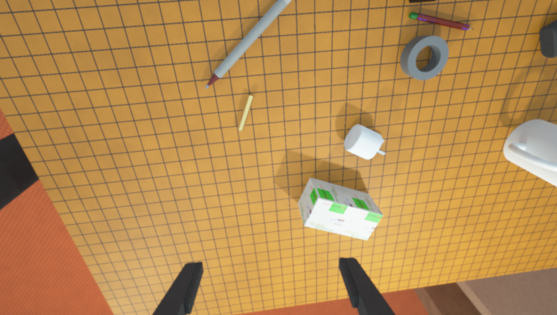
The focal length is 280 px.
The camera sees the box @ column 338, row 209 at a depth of 39 cm.
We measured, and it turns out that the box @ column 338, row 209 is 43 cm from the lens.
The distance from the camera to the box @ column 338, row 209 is 43 cm.
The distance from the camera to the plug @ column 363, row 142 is 41 cm.
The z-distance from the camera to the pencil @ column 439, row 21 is 37 cm.
